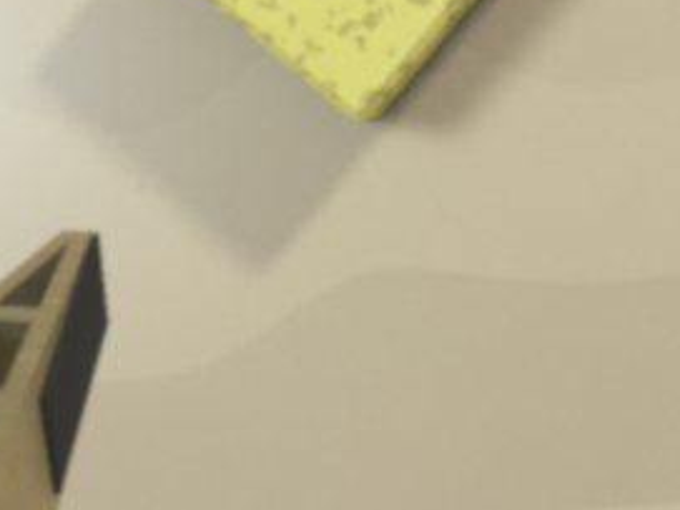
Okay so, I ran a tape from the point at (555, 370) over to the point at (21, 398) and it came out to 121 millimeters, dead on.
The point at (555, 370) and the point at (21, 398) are 121 millimeters apart.
